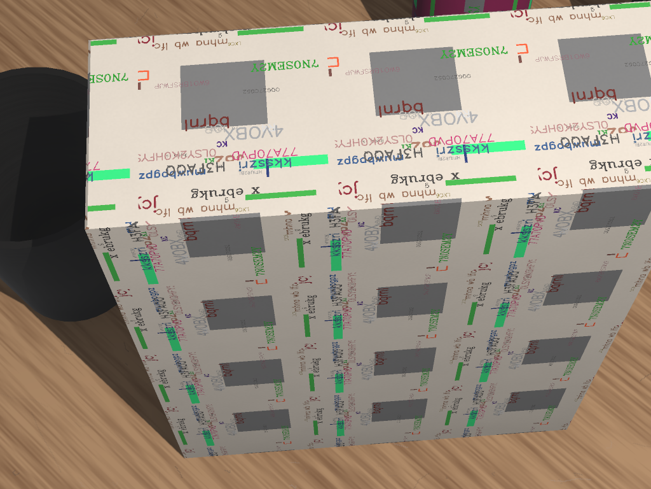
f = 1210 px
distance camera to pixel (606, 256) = 0.353 meters
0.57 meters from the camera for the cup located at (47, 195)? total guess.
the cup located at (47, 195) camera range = 0.537 meters
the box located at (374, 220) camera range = 0.322 meters
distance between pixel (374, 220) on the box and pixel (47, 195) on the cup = 0.256 meters
